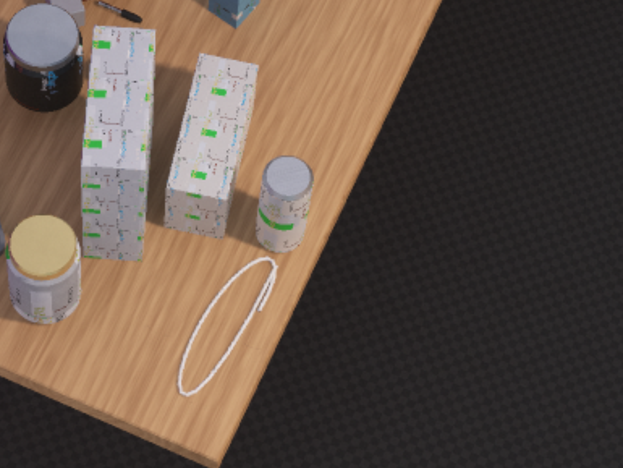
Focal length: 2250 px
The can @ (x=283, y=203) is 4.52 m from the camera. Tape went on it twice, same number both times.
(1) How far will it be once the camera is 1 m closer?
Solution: Going by the figure you gave, it's 3.52 m.
